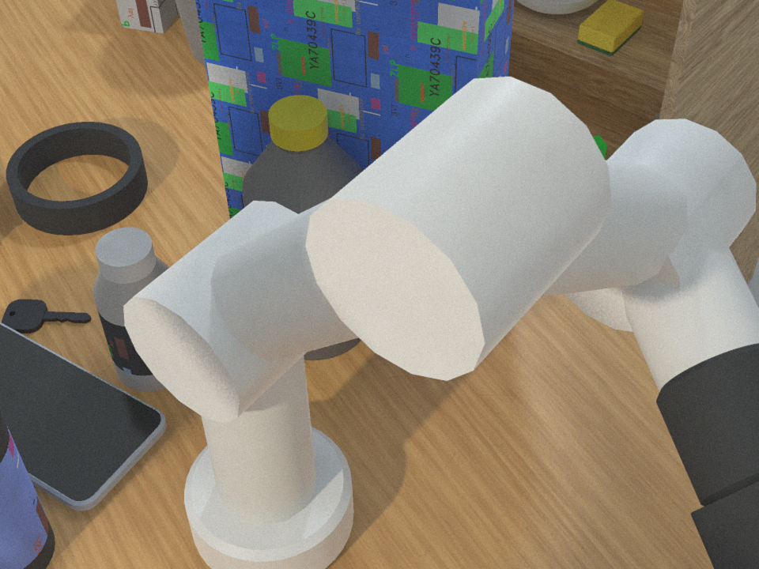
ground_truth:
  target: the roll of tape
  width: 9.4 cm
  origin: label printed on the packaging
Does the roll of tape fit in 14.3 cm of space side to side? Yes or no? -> Yes
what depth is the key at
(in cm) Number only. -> 72.2
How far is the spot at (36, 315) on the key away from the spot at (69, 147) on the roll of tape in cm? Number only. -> 16.6
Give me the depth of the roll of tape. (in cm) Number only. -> 83.2
